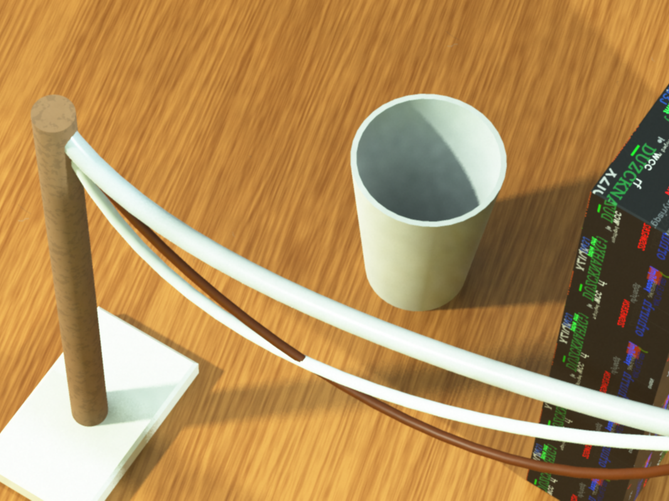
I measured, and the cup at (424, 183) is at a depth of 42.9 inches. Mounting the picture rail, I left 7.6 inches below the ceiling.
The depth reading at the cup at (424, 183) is 42.9 inches.
